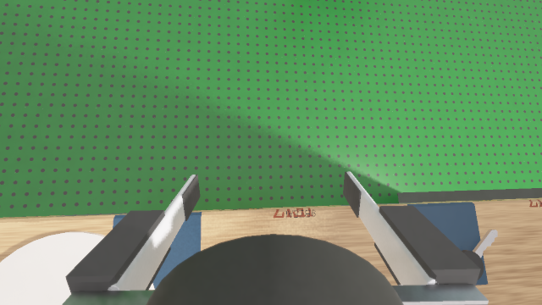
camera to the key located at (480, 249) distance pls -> about 19 cm
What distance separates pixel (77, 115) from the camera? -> about 94 cm
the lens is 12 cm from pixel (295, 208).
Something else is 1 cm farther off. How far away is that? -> 13 cm
